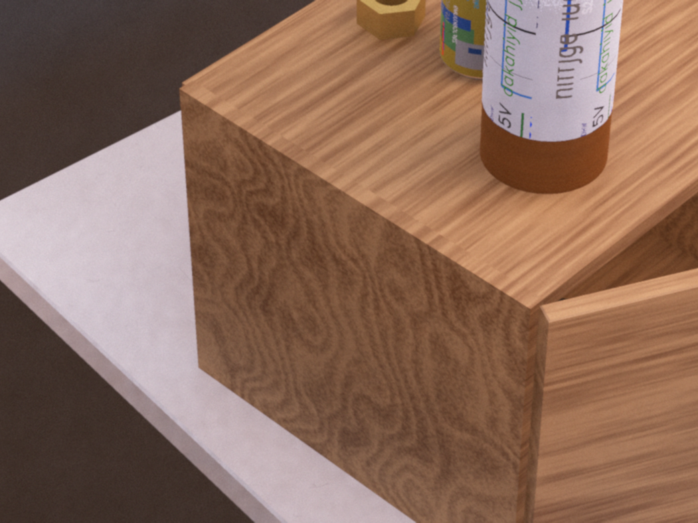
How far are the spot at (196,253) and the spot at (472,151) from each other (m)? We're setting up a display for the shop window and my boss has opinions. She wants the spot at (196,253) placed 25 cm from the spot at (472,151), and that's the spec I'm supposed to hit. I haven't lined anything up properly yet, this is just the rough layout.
The spot at (196,253) and the spot at (472,151) are 0.22 m apart.

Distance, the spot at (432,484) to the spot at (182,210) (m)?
Measured in 3D, the distance from the spot at (432,484) to the spot at (182,210) is 0.36 m.

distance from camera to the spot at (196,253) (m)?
Measured from the camera, the spot at (196,253) is 1.49 m away.

